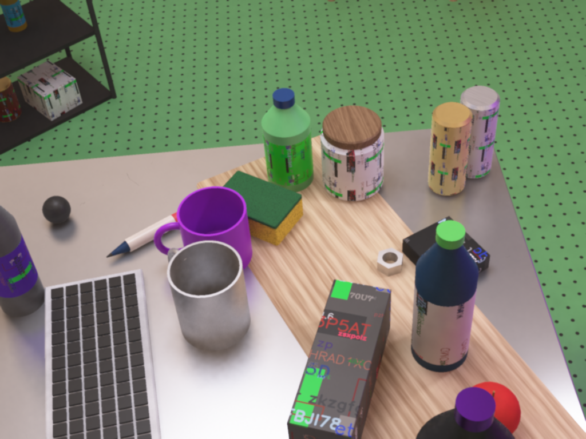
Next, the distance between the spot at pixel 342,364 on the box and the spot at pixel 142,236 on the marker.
380 millimetres
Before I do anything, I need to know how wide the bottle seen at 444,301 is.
67 millimetres
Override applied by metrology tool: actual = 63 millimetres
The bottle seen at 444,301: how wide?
63 millimetres
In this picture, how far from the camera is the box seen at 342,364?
920 millimetres
